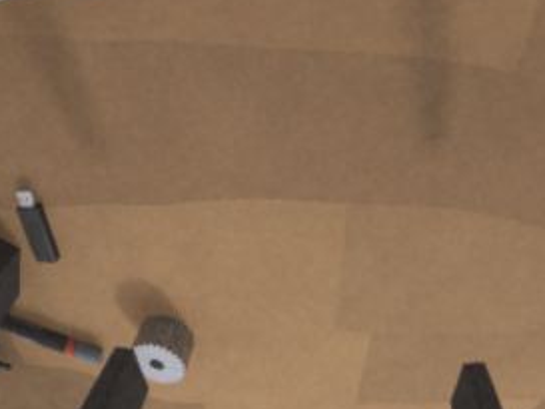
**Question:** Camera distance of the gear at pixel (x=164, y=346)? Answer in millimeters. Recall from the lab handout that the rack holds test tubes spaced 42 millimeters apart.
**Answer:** Roughly 172 millimeters from the viewpoint.

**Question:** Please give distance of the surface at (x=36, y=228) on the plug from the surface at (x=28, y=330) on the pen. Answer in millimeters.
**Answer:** 69 millimeters

